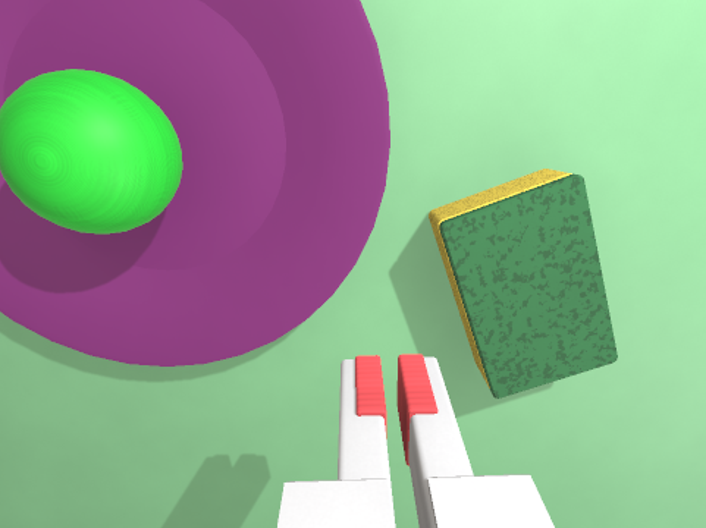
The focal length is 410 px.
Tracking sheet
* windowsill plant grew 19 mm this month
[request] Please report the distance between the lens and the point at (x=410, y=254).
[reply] 229 mm.
